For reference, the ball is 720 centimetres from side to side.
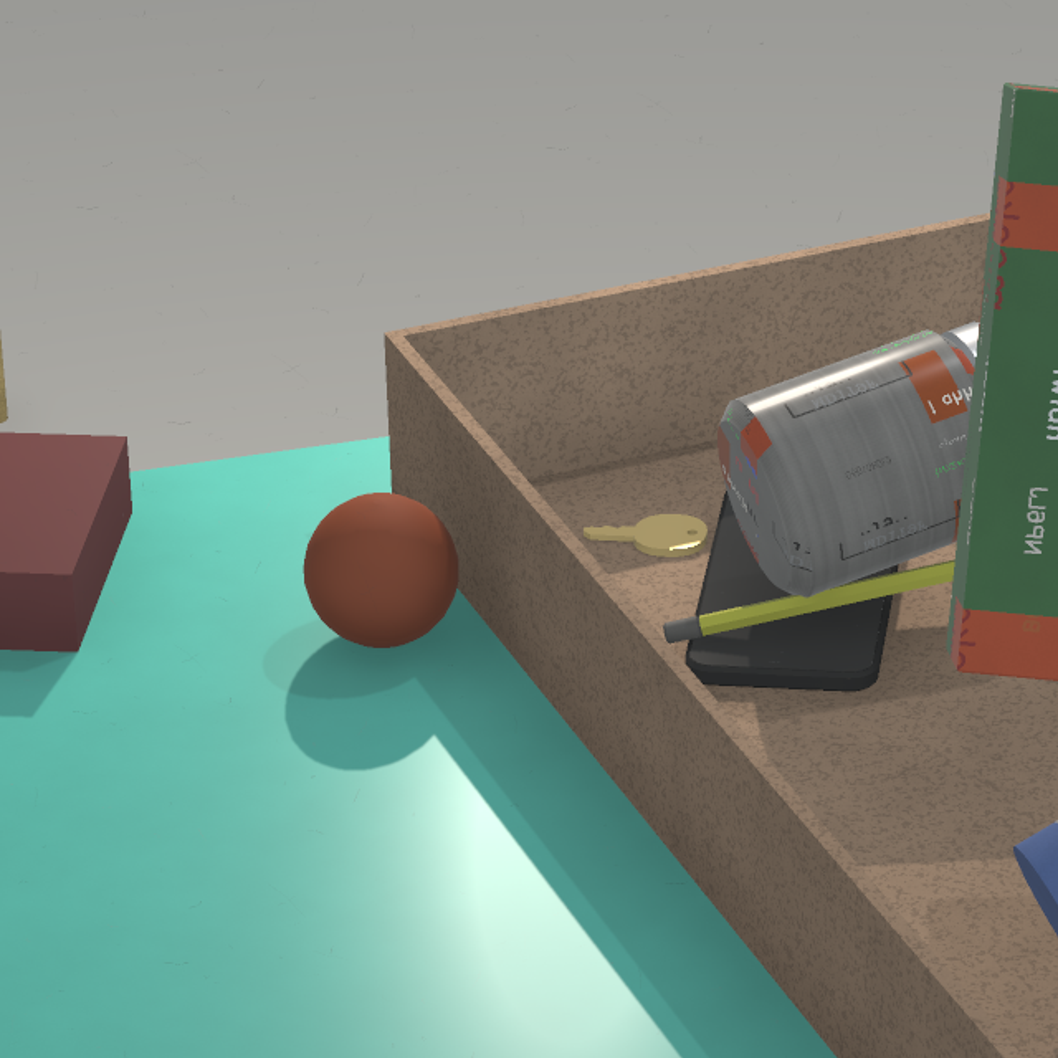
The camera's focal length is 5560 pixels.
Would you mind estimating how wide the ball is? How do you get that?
720 centimetres can't be right, so I'll go by the picture.
Distance from the camera ≈ 201.8 cm
Endpoints: (327, 515), (436, 624)
Size in pixels = √((436 - 327)² + (624 - 515)²) = 154 px
True size = distance from the camera · size in pixels / focal length = 201.8 · 154 / 5560 = 5.6 cm
